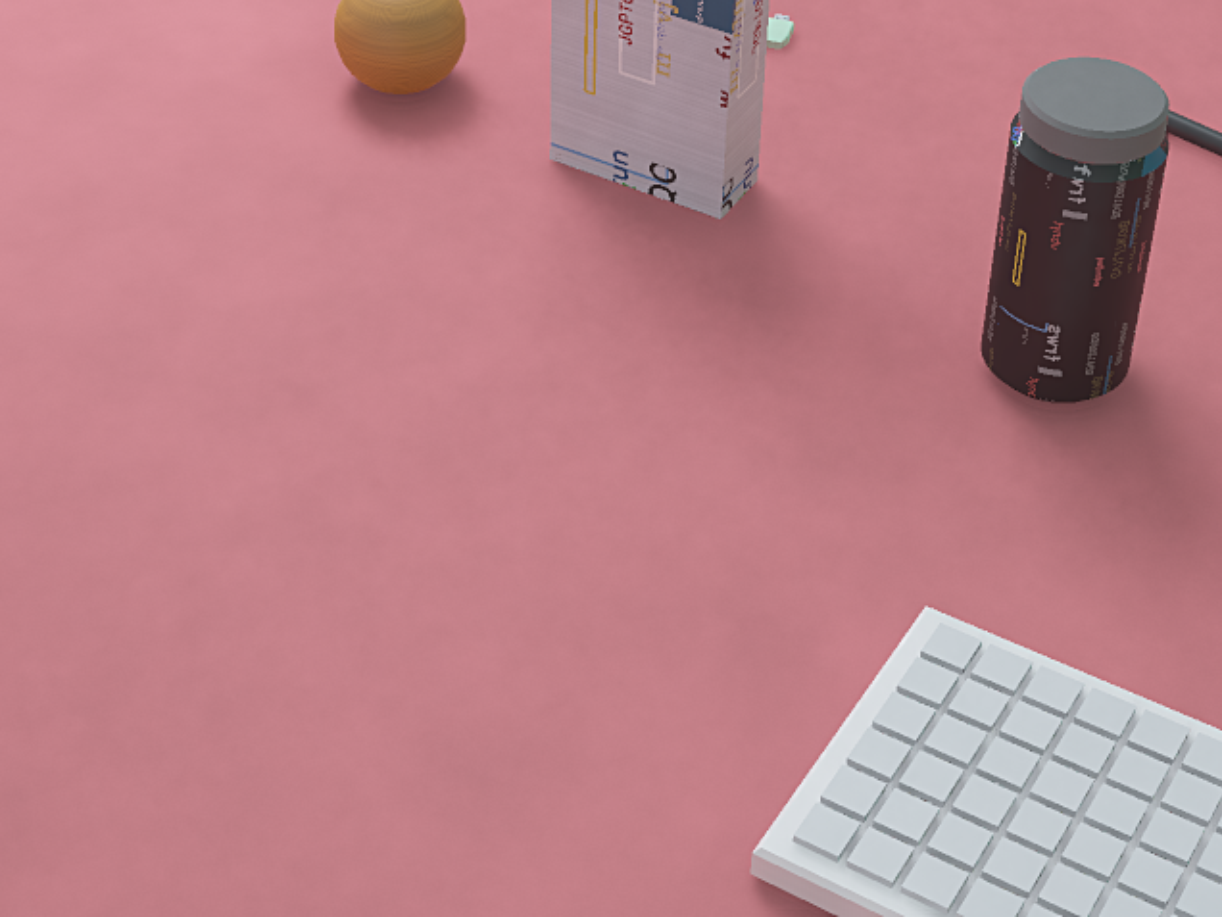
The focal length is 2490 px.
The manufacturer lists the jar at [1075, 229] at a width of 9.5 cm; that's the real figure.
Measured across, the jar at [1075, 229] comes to 9.5 cm.
